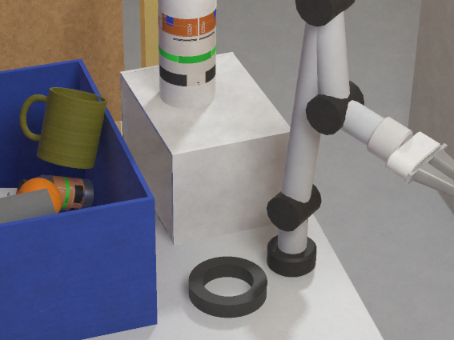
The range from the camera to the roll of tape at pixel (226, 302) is 6.7 ft.
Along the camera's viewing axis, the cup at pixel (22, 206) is 6.4 ft out.
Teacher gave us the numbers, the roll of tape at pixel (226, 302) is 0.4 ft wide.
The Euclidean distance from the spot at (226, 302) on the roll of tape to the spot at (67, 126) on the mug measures 1.2 ft.
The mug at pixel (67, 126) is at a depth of 7.2 ft.
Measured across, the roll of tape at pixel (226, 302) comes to 0.4 ft.
